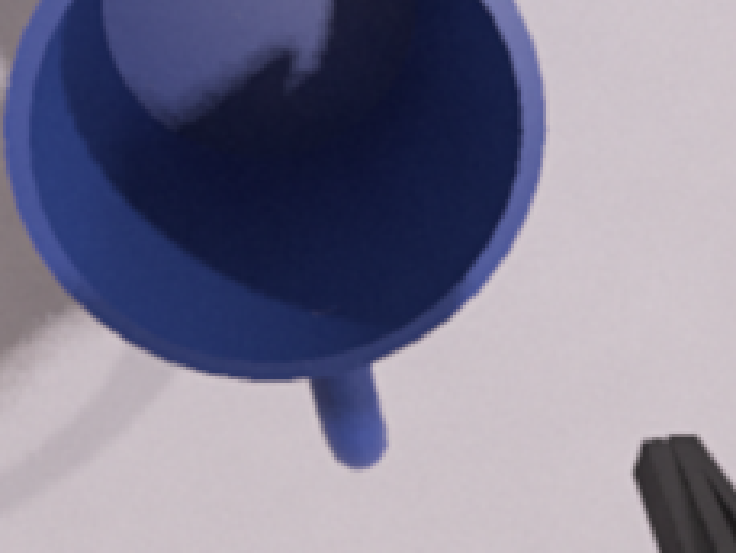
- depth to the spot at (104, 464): 24.6 centimetres.
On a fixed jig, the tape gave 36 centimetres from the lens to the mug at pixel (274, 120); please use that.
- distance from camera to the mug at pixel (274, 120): 36 centimetres.
